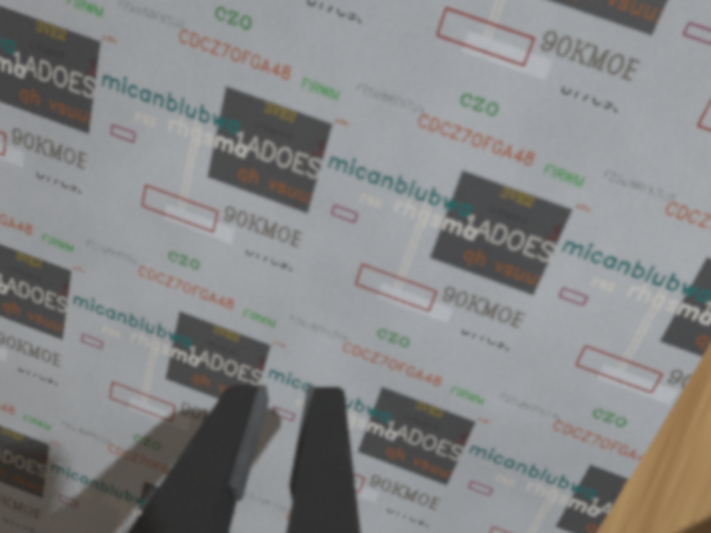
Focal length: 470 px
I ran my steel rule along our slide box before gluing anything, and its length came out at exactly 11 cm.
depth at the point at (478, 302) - 10 cm
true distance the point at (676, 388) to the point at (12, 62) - 17 cm
